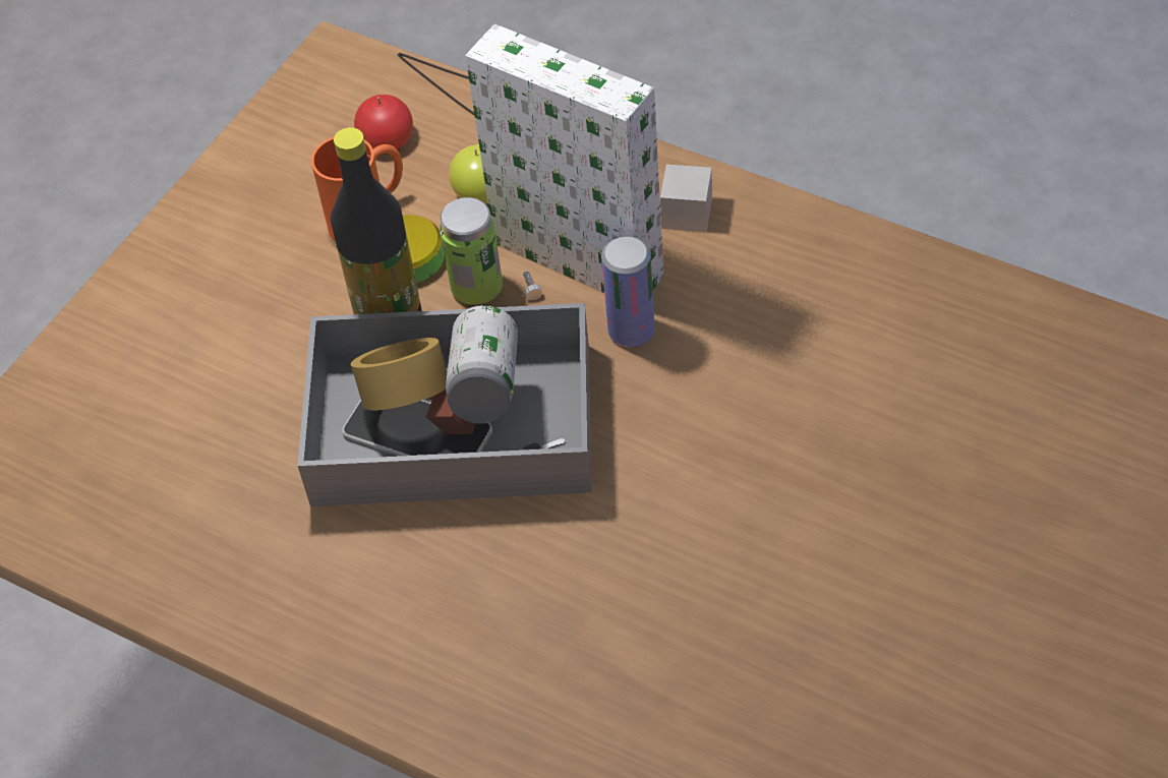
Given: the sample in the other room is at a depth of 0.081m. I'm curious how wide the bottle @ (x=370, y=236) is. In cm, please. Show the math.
Depth ≈ 207.9 cm
Endpoints: (333, 230), (402, 215)
Span in the image = √((402 - 333)² + (230 - 215)²) = 71 px
Focal length ≈ 1970 px
Physical span = depth × span in the image / focal length = 207.9 × 71 / 1970 = 7.5 cm
